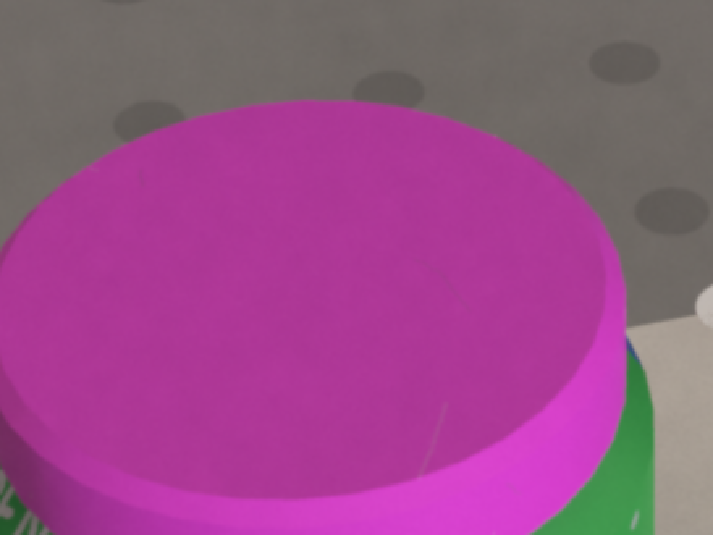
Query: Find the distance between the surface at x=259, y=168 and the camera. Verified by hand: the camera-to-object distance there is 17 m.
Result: Roughly 16.7 inches. The 17 m figure must have the wrong number or unit.
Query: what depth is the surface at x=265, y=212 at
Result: approximately 16.5 inches
